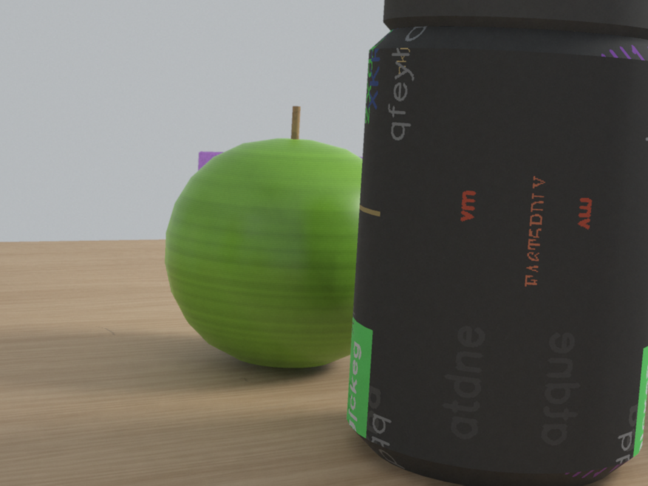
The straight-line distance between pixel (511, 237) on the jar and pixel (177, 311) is 21.9 cm.
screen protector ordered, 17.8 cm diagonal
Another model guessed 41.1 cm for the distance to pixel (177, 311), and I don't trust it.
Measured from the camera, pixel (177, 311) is 42.9 cm away.
